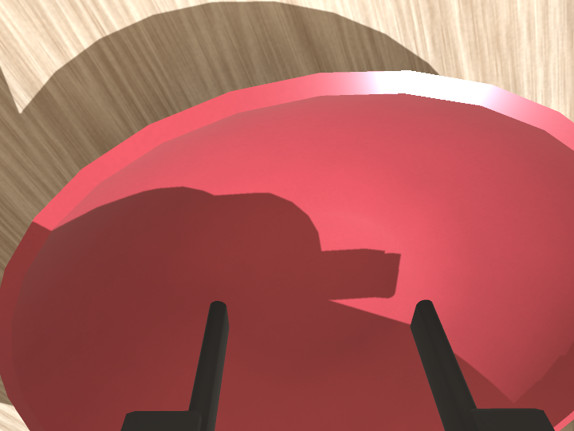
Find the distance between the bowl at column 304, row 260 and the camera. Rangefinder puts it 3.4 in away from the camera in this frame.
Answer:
3.4 in.
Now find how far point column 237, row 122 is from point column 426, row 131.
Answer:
1.2 in.
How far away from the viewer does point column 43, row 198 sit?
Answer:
3 in.
